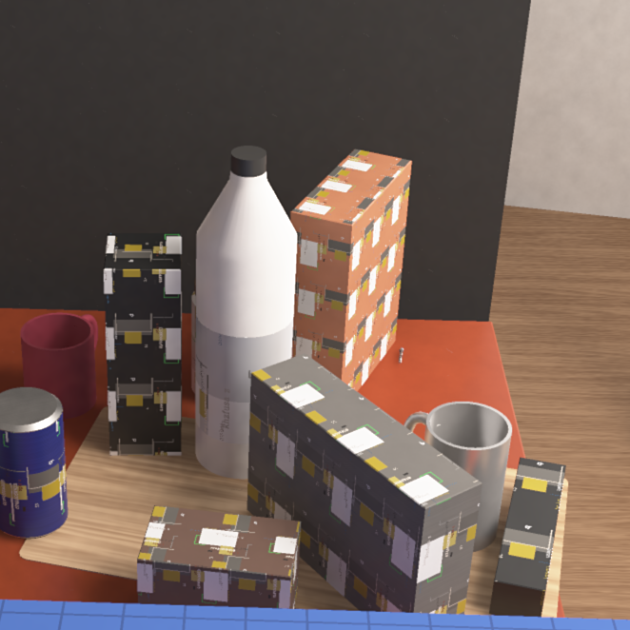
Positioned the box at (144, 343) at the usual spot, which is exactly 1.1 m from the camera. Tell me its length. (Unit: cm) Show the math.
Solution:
Depth ~ 110.0 cm (given)
Opposite edges: (142, 233), (142, 455)
Size in the image = 455 - 233 = 222 px
Focal length ~ 1440 px
Physical size = depth * size in the image / focal length = 110.0 * 222 / 1440 = 17.0 cm
